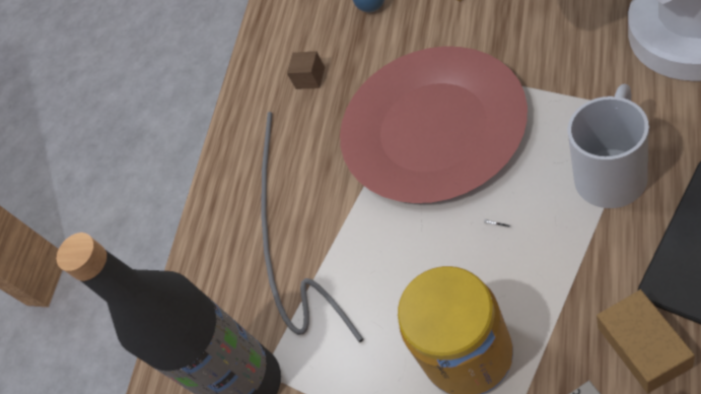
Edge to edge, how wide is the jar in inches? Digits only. 3.2
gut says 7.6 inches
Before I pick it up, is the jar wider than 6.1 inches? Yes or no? No
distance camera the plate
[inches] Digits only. 34.3
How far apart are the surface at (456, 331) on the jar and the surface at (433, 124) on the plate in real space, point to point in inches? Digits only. 12.2
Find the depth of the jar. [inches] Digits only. 24.7
